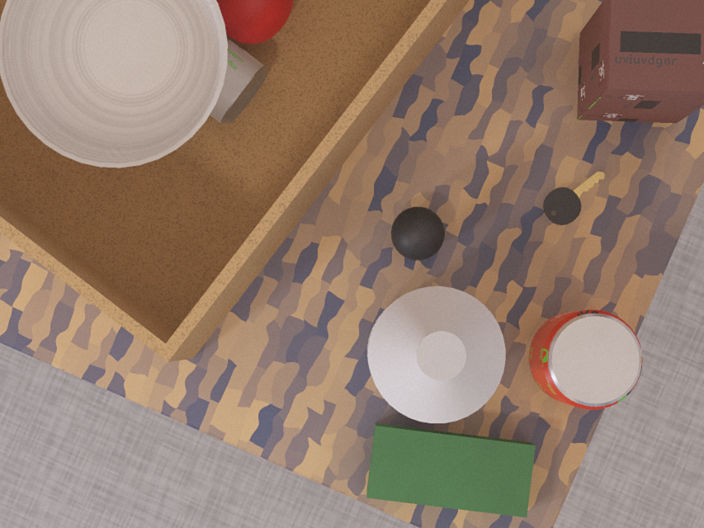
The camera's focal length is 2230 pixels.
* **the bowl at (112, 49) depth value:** 1.53 meters
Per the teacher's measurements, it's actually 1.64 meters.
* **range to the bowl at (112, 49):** 1.64 meters
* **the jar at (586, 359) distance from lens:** 1.62 meters
